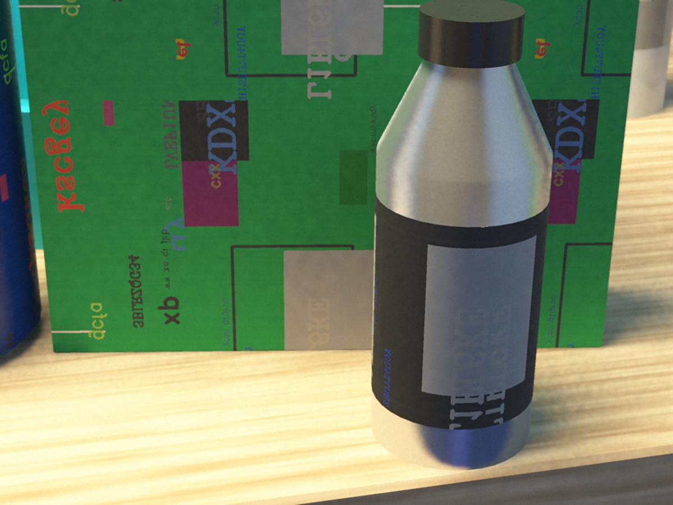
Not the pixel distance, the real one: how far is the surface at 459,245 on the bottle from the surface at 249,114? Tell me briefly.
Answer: About 3.9 inches.
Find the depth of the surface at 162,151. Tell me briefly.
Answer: About 16.5 inches from the camera.
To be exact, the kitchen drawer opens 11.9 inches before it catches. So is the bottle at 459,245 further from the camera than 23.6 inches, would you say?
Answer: no
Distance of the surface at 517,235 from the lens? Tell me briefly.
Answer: 14.1 inches.
